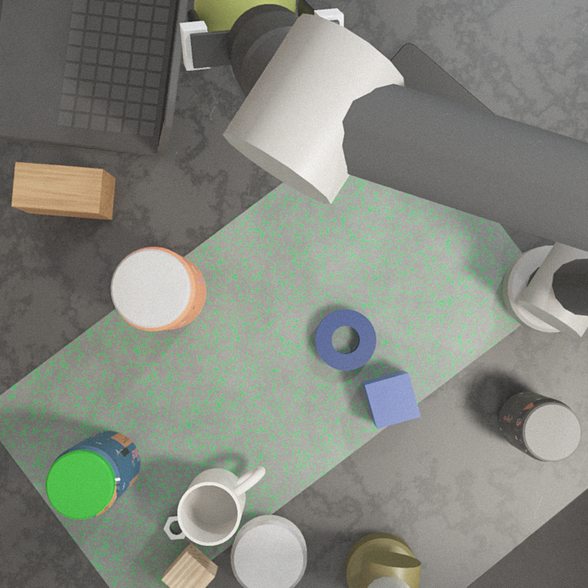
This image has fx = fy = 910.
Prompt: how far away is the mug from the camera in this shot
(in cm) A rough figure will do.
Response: Approximately 104 centimeters.

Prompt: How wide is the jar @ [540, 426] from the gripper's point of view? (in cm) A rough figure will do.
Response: Approximately 6 centimeters.

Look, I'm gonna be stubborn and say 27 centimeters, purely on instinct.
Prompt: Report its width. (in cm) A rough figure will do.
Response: Approximately 6 centimeters.

